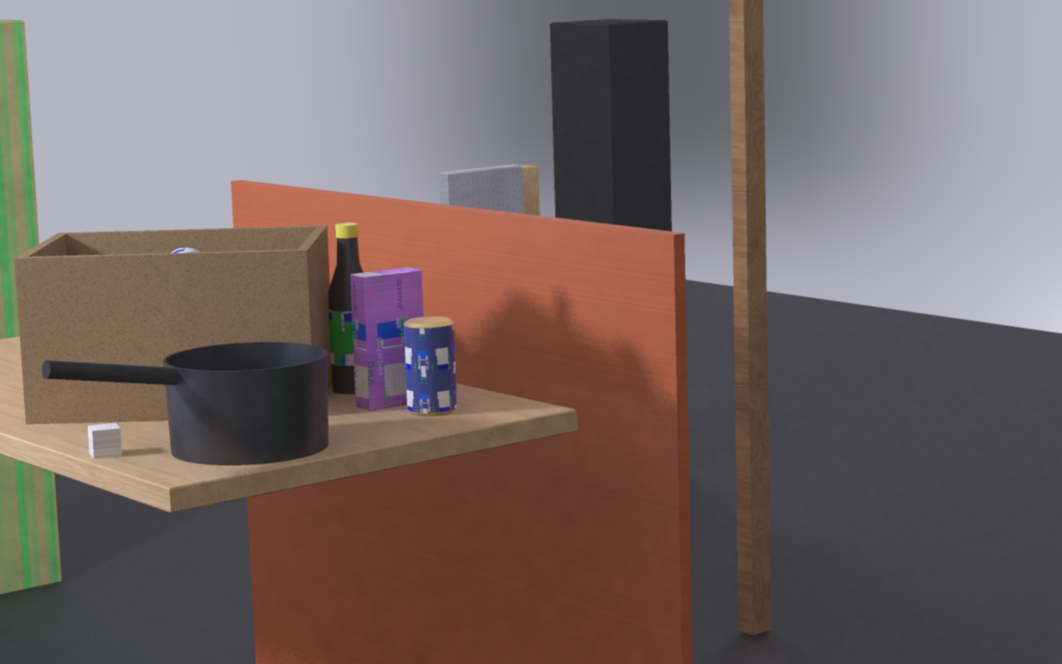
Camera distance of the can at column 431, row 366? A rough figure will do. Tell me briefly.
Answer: Maybe 3 metres.
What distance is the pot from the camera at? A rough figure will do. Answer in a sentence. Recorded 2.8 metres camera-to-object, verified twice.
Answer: No need to estimate: it's 2.8 metres.
